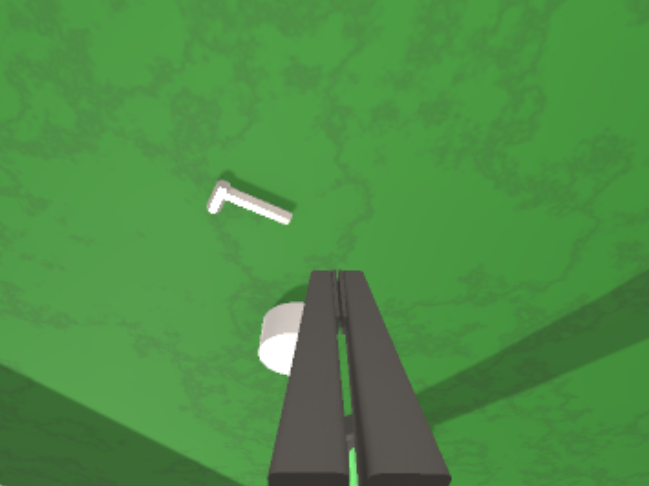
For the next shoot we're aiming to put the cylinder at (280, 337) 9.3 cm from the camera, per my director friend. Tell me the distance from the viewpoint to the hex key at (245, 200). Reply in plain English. The hex key at (245, 200) has a depth from the camera of 20.1 cm.
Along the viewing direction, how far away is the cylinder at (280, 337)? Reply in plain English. The depth of the cylinder at (280, 337) is 25.5 cm.
